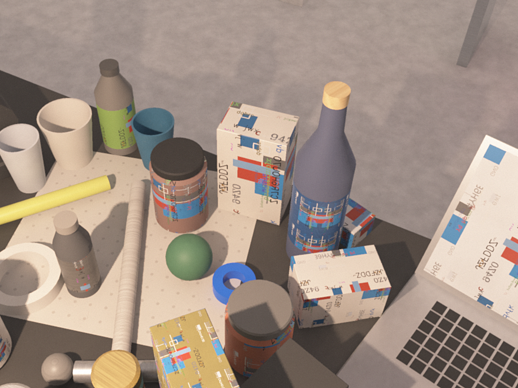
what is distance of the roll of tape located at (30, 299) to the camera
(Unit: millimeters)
around 870 mm
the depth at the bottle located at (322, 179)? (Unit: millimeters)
around 787 mm
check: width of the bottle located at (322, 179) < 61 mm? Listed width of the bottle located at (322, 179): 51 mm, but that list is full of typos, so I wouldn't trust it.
no
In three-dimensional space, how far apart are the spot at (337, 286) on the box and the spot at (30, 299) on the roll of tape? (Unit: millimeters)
around 412 mm
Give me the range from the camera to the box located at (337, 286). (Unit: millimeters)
around 819 mm
